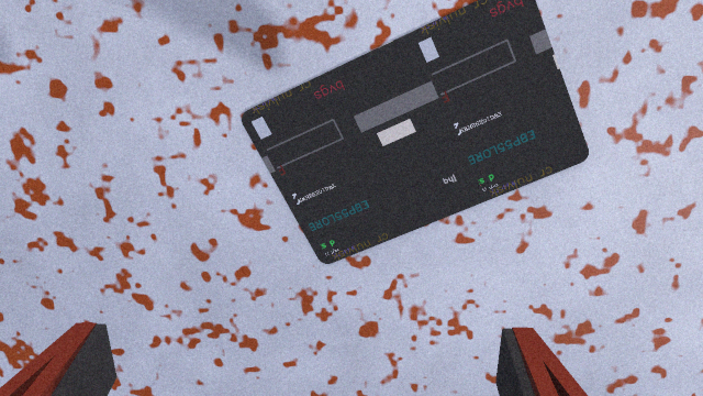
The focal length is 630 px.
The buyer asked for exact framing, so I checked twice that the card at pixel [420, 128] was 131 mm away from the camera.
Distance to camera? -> 131 mm.
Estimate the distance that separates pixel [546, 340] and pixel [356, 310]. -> 46 mm.
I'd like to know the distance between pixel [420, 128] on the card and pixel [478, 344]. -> 57 mm.
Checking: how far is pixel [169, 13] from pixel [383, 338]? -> 88 mm.
